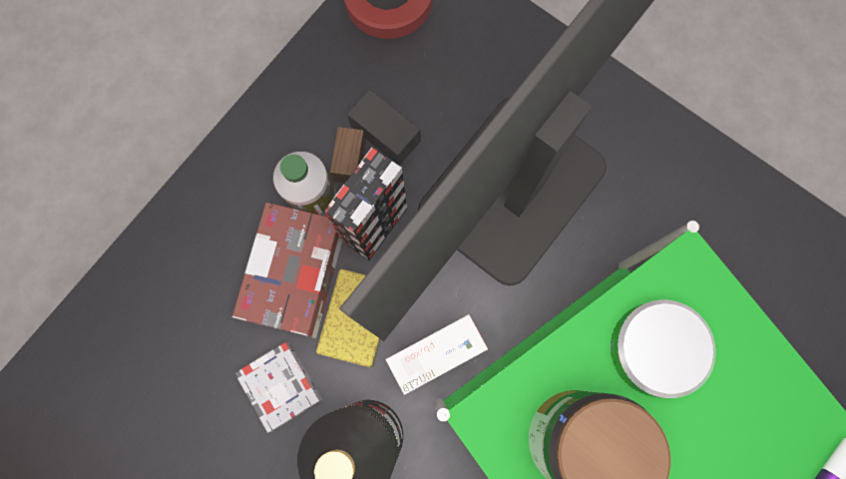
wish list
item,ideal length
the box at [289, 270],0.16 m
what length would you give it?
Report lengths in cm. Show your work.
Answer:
Distance ≈ 82.3 cm
Edge pixels: (274, 327), (305, 212)
Span in pixels = √((305 - 274)² + (327 - 212)²) = 119 px
Focal length ≈ 680 px
Physical span = distance × span in pixels / focal length = 82.3 × 119 / 680 = 14.4 cm
